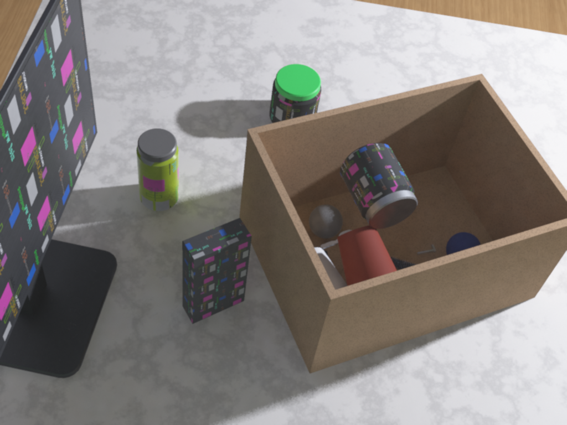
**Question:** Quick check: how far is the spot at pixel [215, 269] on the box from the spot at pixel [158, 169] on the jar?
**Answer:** 8.3 in

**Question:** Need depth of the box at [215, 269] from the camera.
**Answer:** 46.2 in

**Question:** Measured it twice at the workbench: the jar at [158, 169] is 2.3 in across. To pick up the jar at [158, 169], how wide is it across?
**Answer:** 2.3 in

